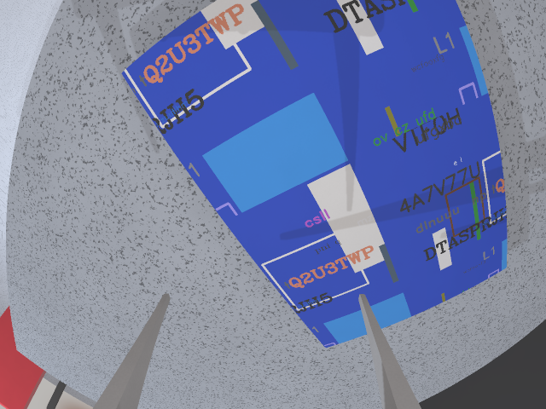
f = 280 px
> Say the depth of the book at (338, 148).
13.9 centimeters
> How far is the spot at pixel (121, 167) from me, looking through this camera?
17.5 centimeters
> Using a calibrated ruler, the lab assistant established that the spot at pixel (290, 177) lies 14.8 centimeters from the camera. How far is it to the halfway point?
7.4 centimeters
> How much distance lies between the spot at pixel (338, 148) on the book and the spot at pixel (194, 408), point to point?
46.4 centimeters
